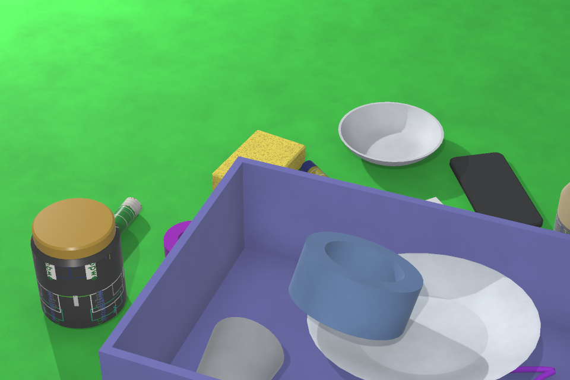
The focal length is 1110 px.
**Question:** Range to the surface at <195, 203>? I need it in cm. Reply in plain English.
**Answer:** Roughly 128.5 centimeters.

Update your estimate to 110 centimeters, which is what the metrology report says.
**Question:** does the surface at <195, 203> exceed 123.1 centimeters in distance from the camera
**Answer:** no

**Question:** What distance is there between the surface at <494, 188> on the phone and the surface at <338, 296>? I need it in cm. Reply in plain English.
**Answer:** 35.3 centimeters

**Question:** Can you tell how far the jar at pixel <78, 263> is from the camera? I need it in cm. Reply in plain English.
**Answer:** Depth: 91.2 centimeters.

